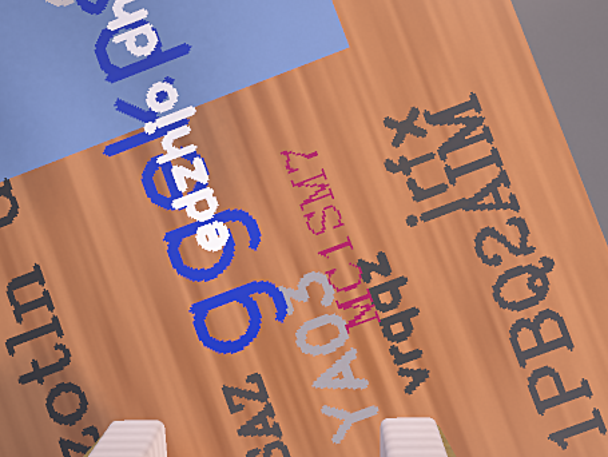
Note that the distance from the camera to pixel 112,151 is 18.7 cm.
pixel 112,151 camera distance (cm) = 18.7
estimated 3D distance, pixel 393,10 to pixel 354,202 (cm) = 6.1
